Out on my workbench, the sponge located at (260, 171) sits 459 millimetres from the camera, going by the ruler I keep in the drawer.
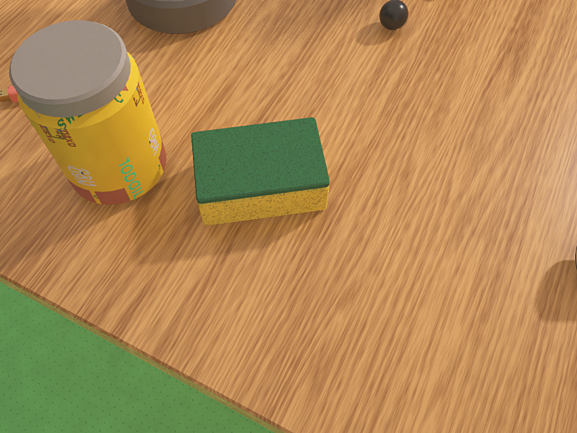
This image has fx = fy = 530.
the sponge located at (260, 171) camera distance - 459 millimetres
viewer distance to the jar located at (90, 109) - 389 millimetres
